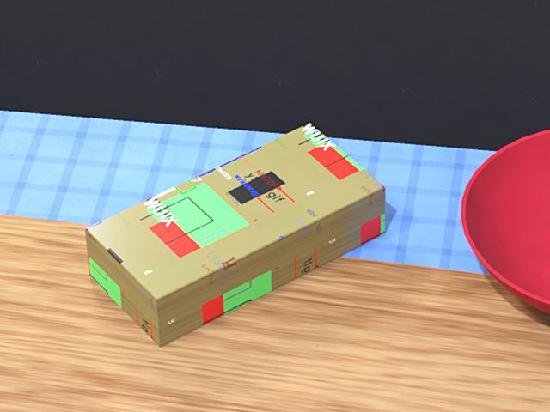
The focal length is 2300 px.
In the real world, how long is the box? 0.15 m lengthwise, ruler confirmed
0.15 m.
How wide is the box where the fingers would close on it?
0.07 m.
